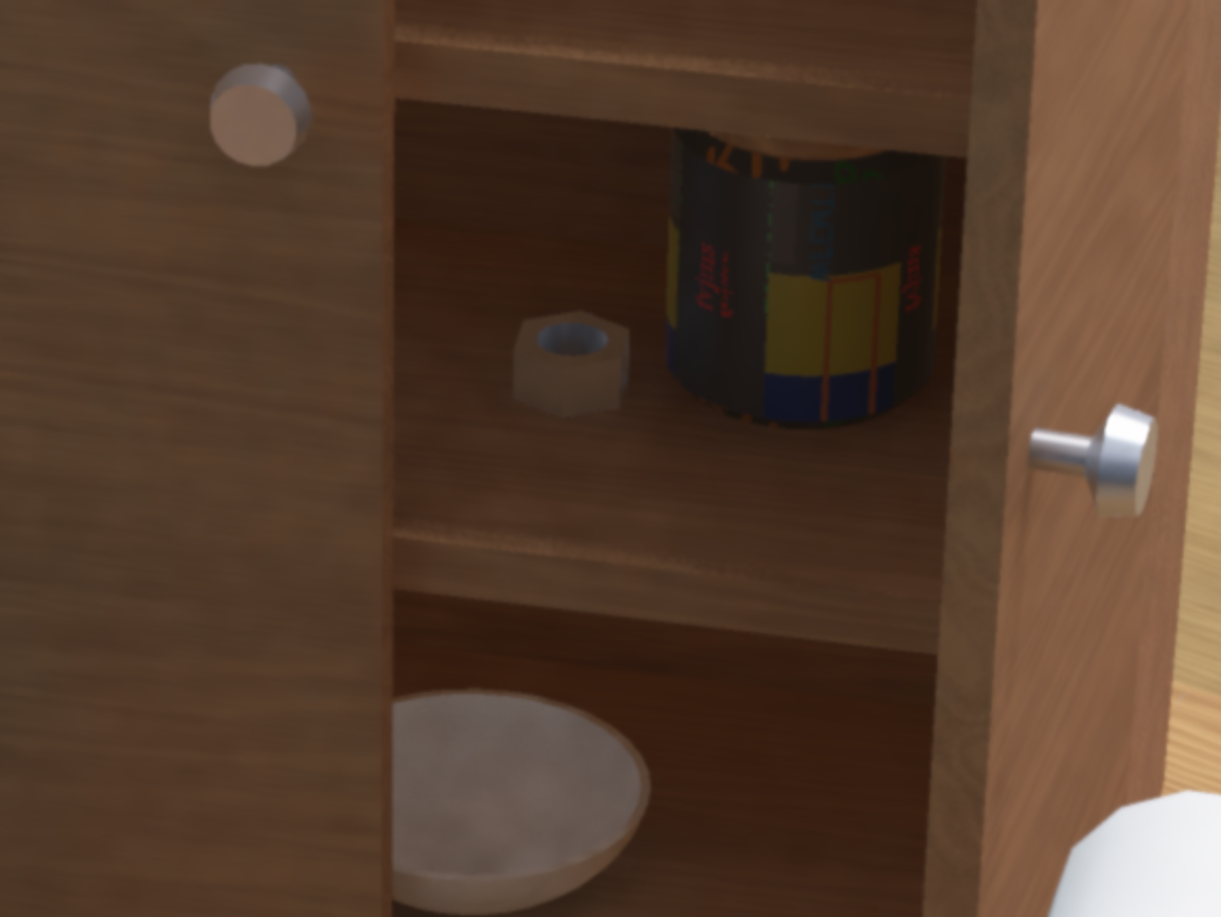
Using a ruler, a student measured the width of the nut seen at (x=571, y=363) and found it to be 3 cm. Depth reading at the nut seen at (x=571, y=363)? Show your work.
True span ≈ 3.0 cm (given)
Opposite edges: (515, 364), (628, 364)
Span in pixels = 628 - 515 = 113 px
Focal length ≈ 5920 px
Distance from the camera = focal length × true span / span in pixels = 5920 × 3.0 / 113 = 157.2 cm
